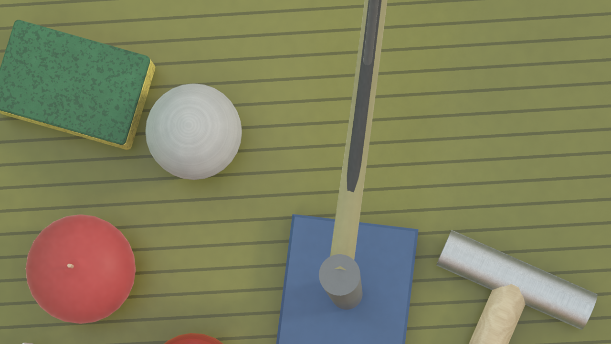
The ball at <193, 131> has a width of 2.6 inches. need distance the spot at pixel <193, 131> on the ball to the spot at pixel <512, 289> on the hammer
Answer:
Straight line: 9.7 inches.
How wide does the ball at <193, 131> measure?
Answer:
2.6 inches wide.
